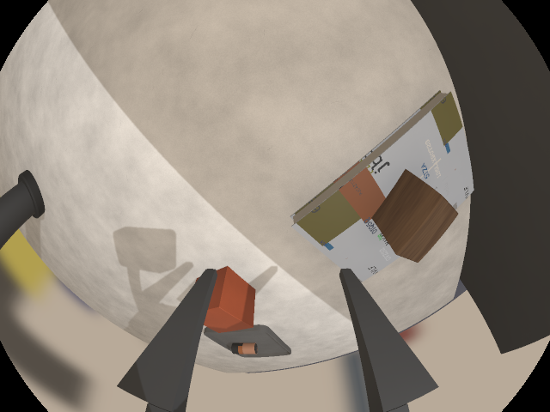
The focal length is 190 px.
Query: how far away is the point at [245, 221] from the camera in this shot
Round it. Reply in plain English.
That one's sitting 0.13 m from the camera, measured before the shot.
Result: Relative to the camera, the point at [245, 221] sits at a depth of 0.13 m.
